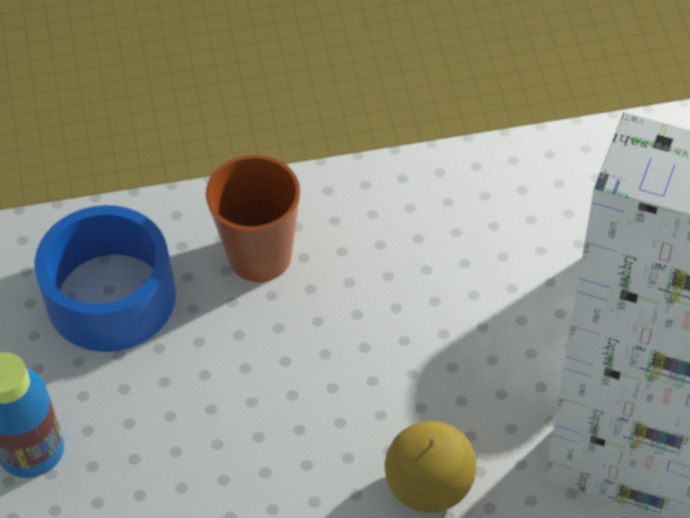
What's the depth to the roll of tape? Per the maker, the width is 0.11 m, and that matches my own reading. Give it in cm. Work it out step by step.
Real size = 11.0 cm, as given
Edges: (41, 294), (170, 262)
Size in pixels = √((170 - 41)² + (294 - 262)²) = 133 px
Focal length ≈ 1680 px
Distance = focal length × real size / size in pixels = 1680 × 11.0 / 133 = 138.9 cm
